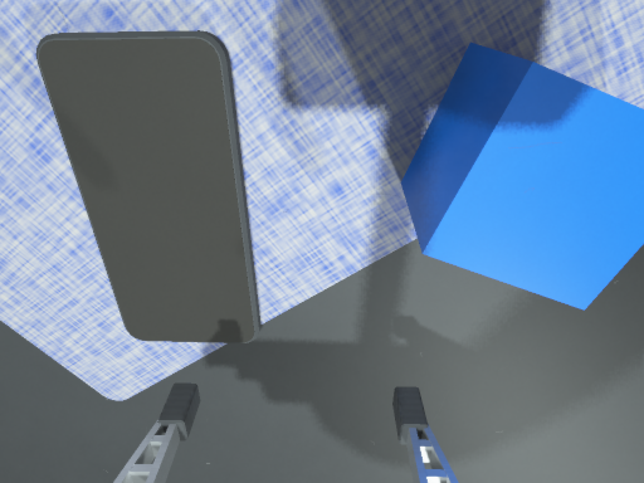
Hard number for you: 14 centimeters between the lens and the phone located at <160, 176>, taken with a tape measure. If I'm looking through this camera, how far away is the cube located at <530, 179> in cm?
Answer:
Around 9.2 centimeters.
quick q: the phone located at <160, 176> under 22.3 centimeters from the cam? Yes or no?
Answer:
Yes.
